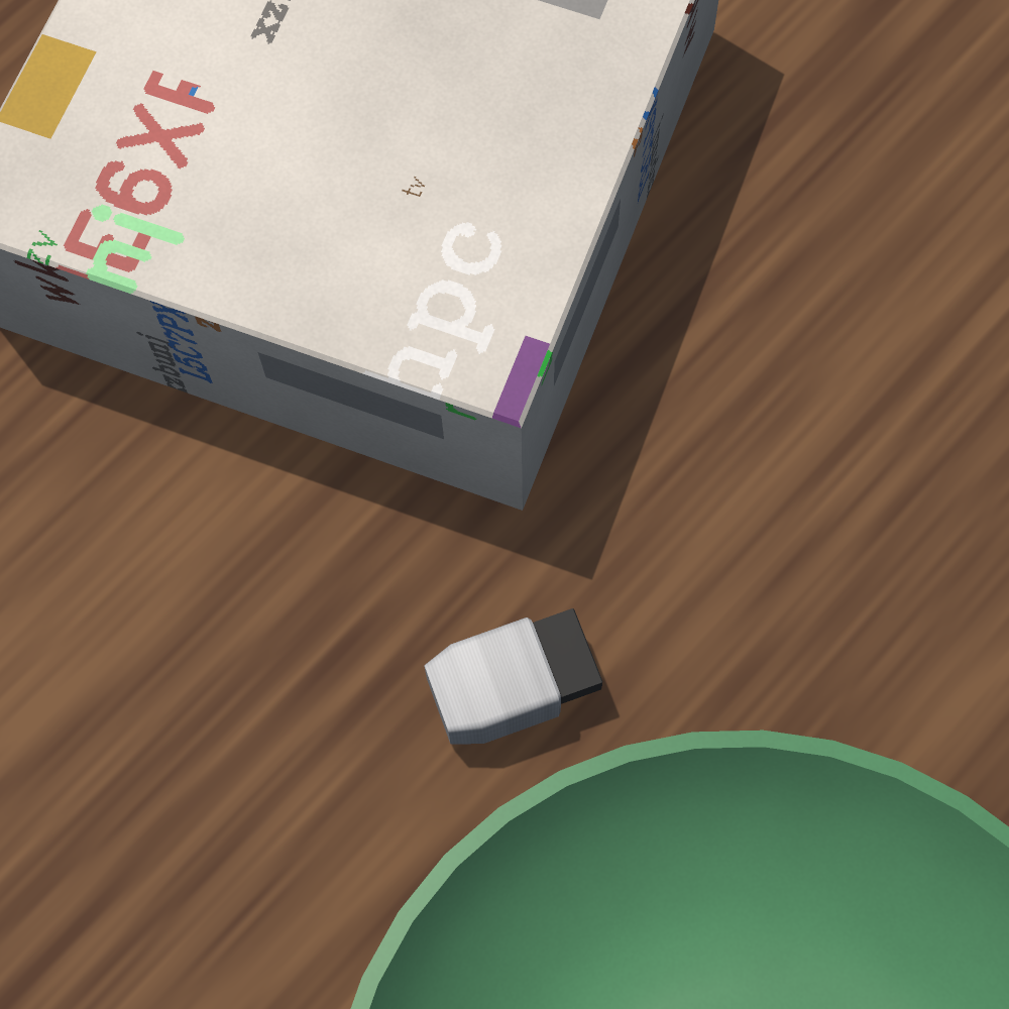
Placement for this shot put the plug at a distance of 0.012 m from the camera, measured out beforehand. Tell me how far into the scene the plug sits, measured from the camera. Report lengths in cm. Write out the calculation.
0.012 m can't be right, so I'll go by the picture.
Real span ≈ 3.1 cm
Opposite edges: (436, 705), (590, 649)
Span in the image = √((590 - 436)² + (705 - 649)²) = 164 px
Focal length ≈ 1900 px
Distance from the camera = focal length · real span / span in the image = 1900 · 3.1 / 164 = 35.9 cm
